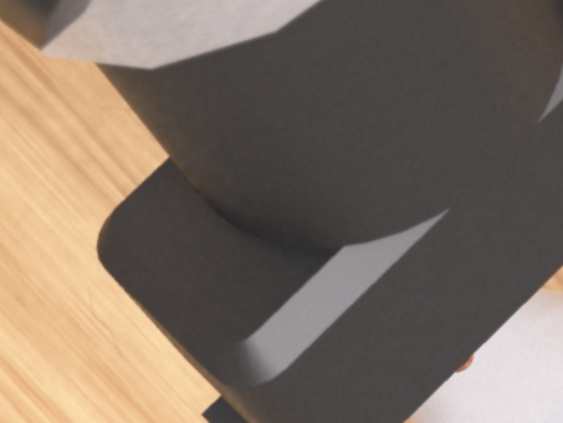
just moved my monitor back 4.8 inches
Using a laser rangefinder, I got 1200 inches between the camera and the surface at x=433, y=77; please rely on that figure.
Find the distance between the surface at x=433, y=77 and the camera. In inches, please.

I think there's been a mix-up: it looks like 11.5 inches, not 1200 inches.

